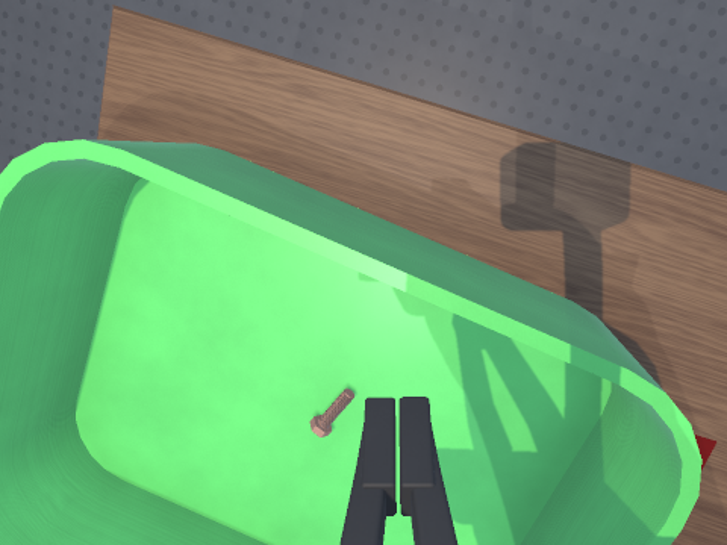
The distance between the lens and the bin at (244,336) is 12 inches.
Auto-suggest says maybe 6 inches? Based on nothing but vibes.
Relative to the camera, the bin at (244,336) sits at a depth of 12 inches.
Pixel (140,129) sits 11 inches from the camera.
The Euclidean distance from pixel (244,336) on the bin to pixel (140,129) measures 5 inches.
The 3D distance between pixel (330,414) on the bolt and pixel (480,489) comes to 4 inches.
